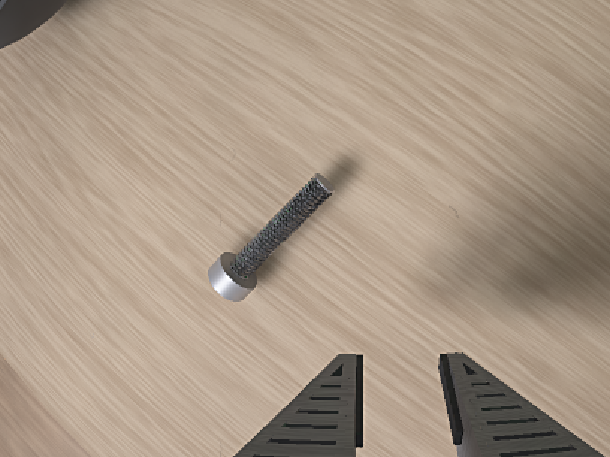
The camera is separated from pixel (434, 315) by 14.2 centimeters.
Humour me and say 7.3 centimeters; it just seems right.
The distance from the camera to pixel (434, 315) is 14.2 centimeters.
